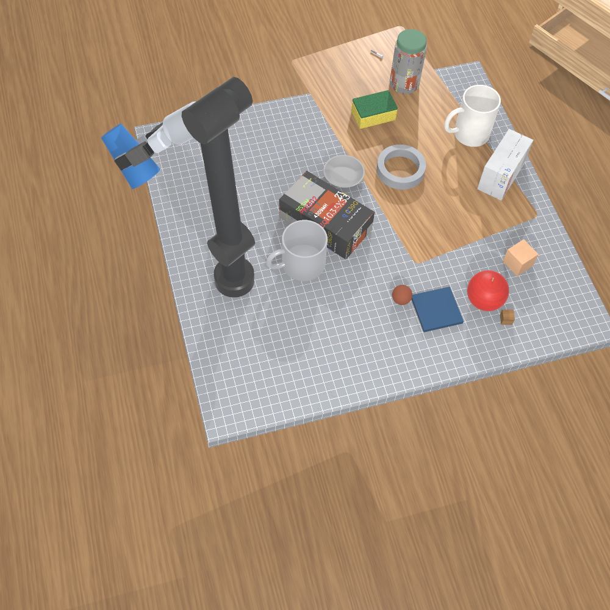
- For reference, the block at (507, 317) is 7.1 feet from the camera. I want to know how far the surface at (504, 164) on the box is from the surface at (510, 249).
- 0.8 feet
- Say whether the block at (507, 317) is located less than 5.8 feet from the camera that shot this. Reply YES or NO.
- NO
